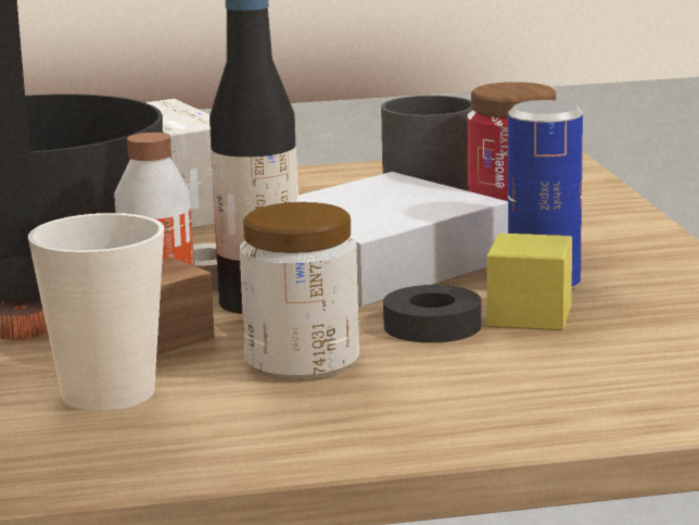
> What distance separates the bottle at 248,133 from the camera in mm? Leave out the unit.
1219
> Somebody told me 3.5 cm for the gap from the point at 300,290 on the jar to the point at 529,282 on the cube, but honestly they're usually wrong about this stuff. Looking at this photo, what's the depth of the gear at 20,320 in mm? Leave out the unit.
1218
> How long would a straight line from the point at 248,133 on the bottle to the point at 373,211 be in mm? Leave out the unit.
152
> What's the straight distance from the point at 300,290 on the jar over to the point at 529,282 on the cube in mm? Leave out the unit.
179
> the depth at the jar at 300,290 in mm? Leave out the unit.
1110
